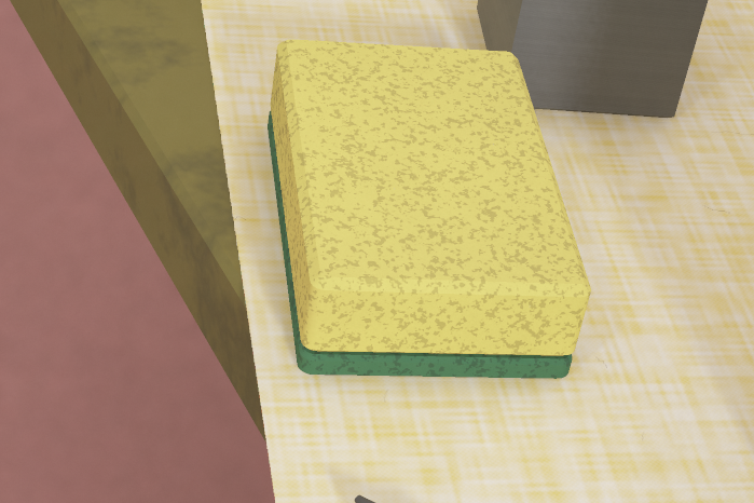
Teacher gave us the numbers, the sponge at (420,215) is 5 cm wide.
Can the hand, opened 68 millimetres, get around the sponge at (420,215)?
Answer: Yes.
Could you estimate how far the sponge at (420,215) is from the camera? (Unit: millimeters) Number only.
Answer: 290
